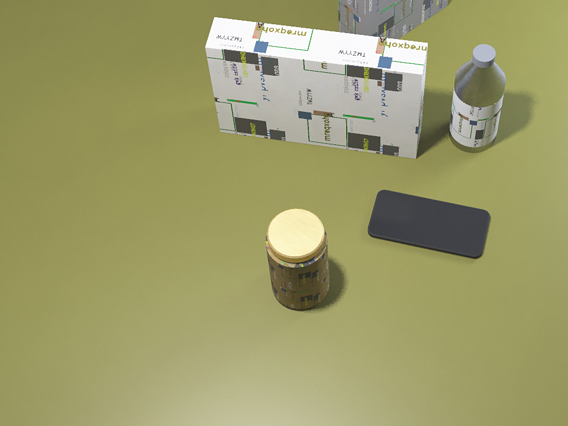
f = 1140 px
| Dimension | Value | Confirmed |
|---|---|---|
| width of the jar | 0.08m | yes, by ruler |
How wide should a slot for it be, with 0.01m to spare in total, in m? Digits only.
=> 0.09
